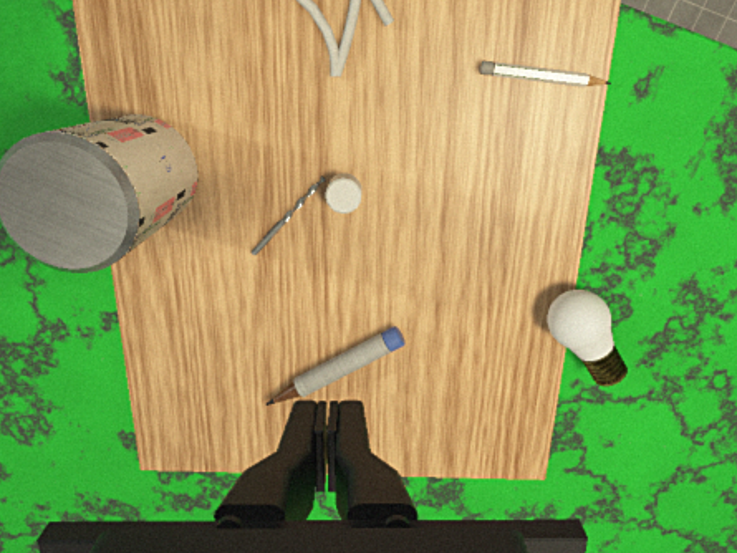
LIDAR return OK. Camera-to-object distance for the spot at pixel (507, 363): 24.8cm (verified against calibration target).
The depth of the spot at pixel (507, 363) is 24.8cm.
